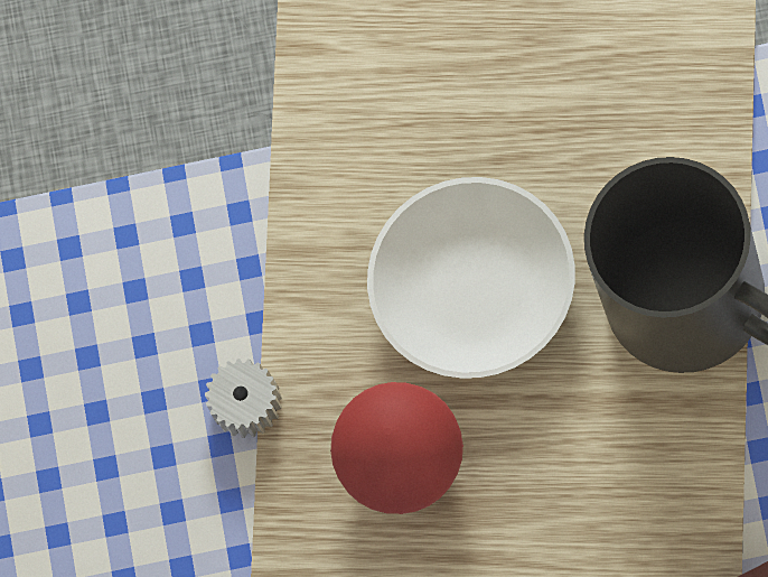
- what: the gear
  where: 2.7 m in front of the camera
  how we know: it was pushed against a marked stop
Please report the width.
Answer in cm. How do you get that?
Distance = 270.0 cm (given)
Edge pixels: (214, 417), (272, 379)
Size in the image = √((272 - 214)² + (417 - 379)²) = 69 px
Focal length ≈ 5350 px
Real size = distance × size in the image / focal length = 270.0 × 69 / 5350 = 3.5 cm
